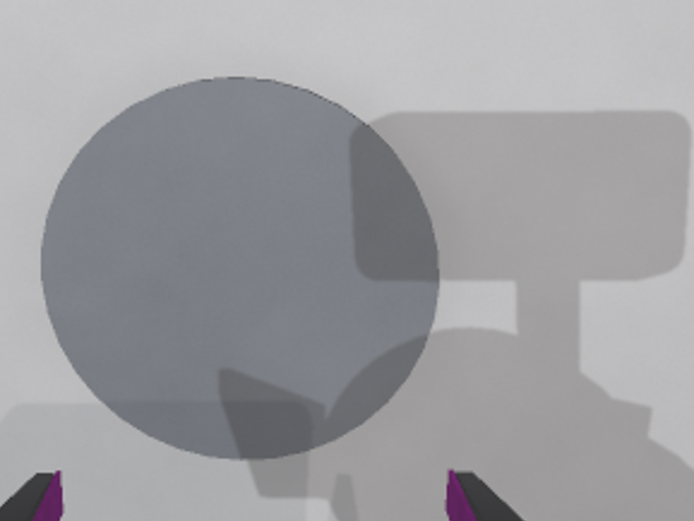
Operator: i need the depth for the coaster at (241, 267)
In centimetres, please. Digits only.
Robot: 21.3
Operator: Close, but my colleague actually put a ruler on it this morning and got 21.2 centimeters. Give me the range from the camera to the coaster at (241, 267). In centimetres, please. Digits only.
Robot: 21.2
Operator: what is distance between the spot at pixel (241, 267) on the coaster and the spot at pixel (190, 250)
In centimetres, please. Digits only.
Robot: 1.4
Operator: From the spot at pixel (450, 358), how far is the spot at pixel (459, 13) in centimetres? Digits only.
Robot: 8.9
